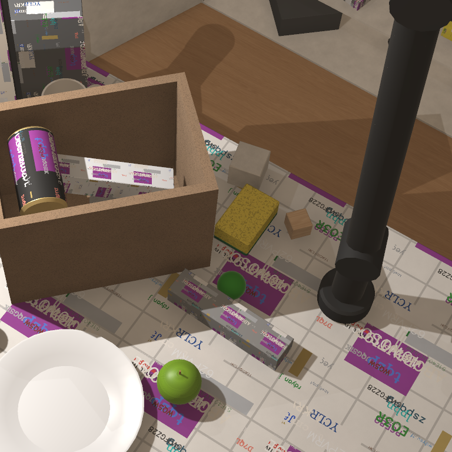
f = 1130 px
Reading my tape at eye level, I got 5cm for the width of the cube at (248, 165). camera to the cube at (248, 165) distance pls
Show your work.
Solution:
Real size = 5.0 cm (your figure)
Edges: (231, 161), (265, 172)
Size in the image = sqrt((265 - 231)**2 + (172 - 161)**2) = 36 px
Depth = focal length * real size / size in the image = 1130 * 5.0 / 36 = 156.9 cm
